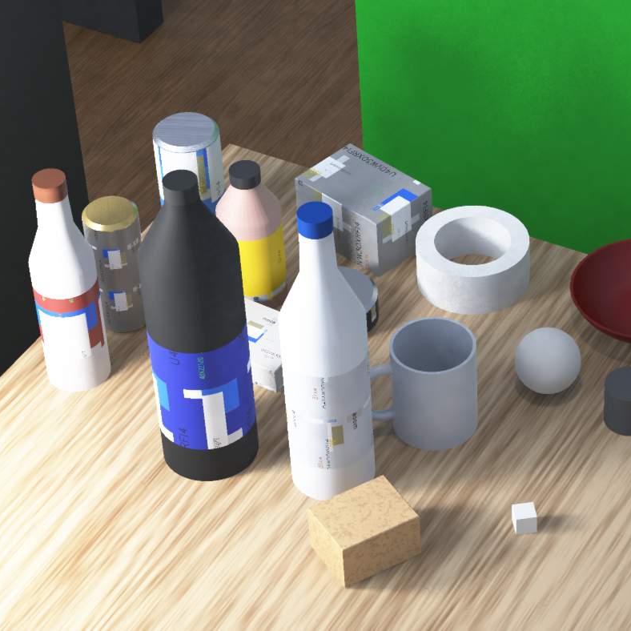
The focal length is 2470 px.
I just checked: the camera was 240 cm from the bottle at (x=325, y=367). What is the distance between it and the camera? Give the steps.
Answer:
Depth ≈ 240.0 cm (from the question)
No estimate is needed, so the answer is 240.0 cm.
